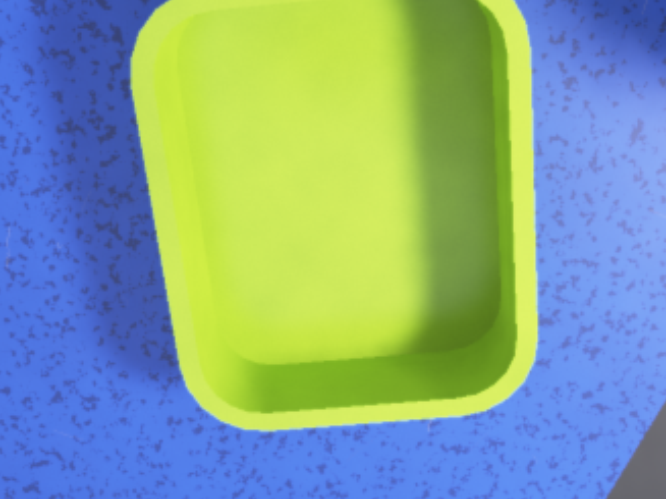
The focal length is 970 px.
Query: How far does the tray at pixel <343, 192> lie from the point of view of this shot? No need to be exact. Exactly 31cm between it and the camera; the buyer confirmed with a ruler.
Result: The tray at pixel <343, 192> is at a depth of 31cm.
